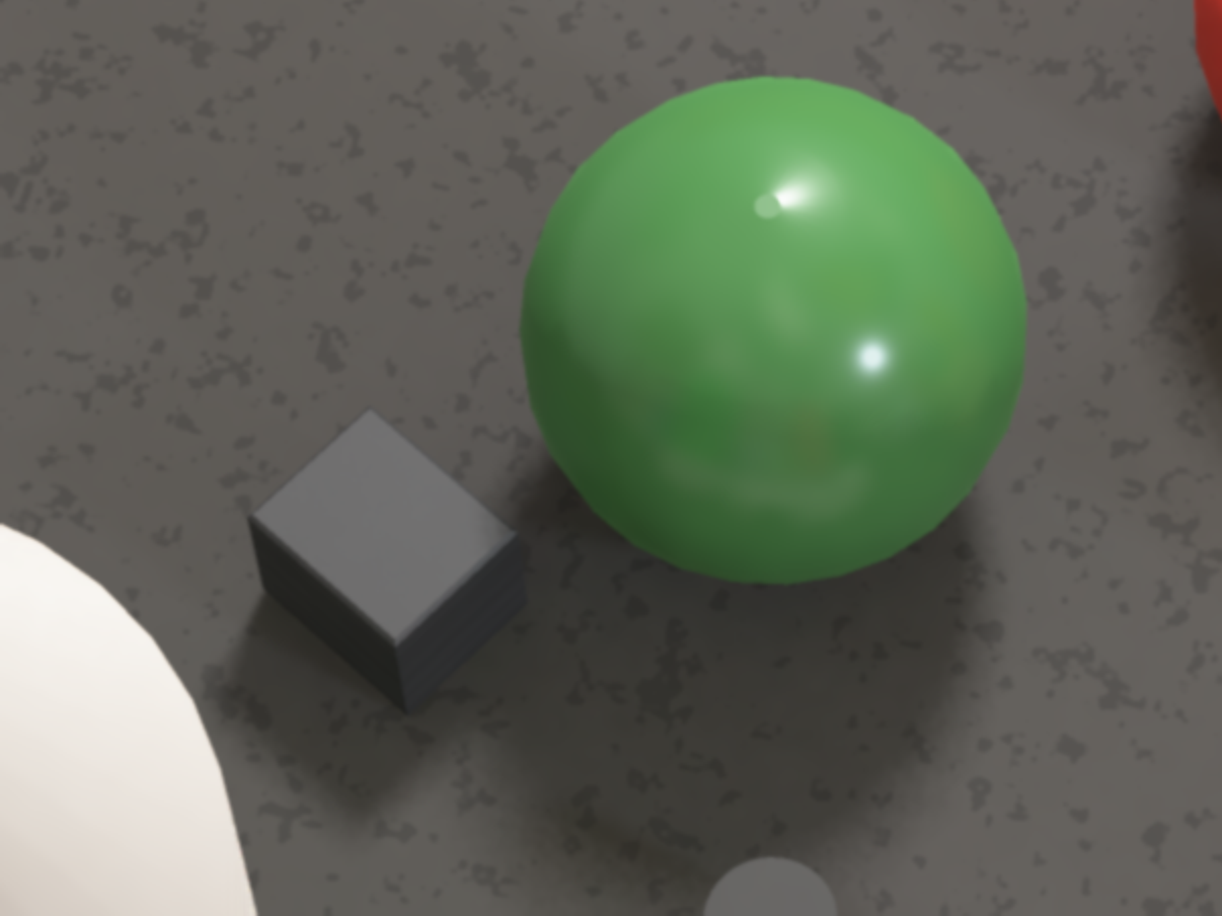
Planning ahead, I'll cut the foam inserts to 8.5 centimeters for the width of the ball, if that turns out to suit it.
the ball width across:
6.7 centimeters.
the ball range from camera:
78.2 centimeters.
